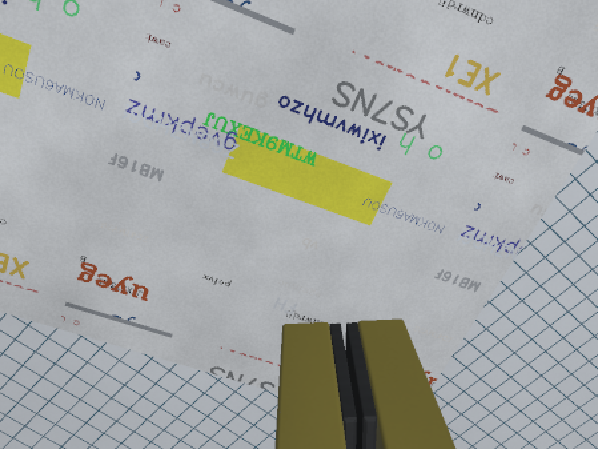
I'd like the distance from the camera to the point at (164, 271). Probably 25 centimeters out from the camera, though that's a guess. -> 19.9 centimeters.
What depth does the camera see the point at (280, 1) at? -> 16.1 centimeters.
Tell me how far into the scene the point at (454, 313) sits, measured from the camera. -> 21.1 centimeters.
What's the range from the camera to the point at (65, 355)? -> 21.3 centimeters.
